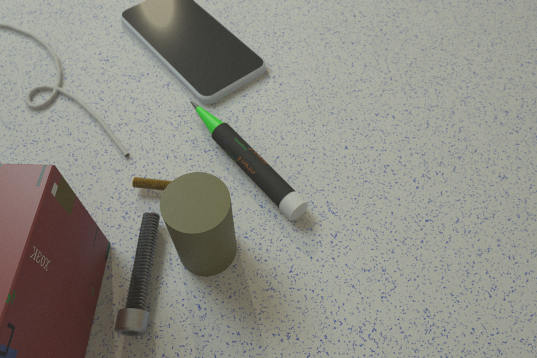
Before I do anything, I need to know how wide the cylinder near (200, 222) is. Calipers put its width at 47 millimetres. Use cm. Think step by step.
Physical size = 4.7 cm (your figure)
There's nothing to calculate: the width is 4.7 cm.
